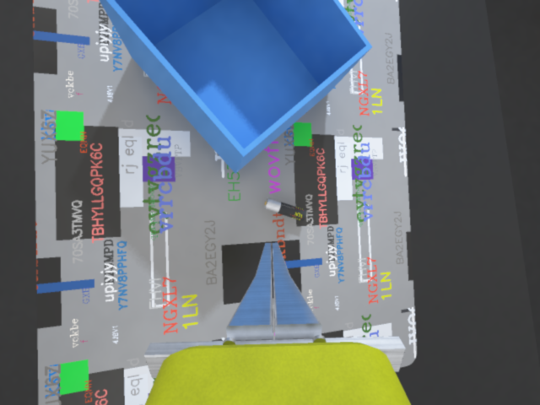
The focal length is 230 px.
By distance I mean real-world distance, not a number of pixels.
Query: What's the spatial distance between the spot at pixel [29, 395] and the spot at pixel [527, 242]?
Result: ~2568 mm
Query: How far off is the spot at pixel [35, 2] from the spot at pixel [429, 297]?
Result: ~583 mm
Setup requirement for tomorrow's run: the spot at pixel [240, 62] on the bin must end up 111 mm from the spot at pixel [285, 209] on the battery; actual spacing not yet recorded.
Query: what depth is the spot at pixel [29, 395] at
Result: ~221 mm
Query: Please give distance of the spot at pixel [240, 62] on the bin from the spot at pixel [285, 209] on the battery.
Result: ~184 mm
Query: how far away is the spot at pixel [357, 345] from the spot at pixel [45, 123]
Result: ~323 mm
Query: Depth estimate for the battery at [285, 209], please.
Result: ~267 mm
